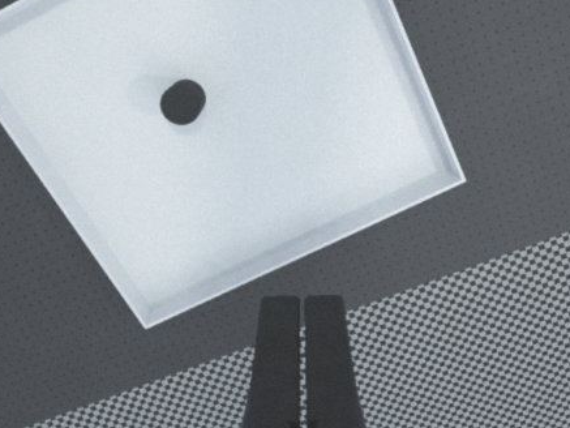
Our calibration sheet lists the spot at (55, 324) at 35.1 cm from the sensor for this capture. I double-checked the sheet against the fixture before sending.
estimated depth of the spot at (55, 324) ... 35.1 cm
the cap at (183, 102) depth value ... 27.5 cm
